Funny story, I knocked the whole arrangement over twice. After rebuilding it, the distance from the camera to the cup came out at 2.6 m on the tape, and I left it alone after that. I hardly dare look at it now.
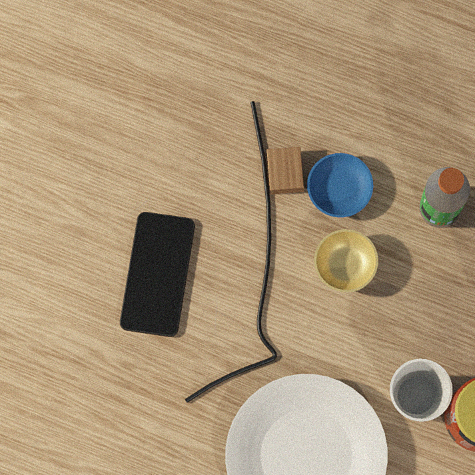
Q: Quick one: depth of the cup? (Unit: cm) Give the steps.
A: Distance from the camera ≈ 260.0 cm (as stated)
Answer: 260.0 cm
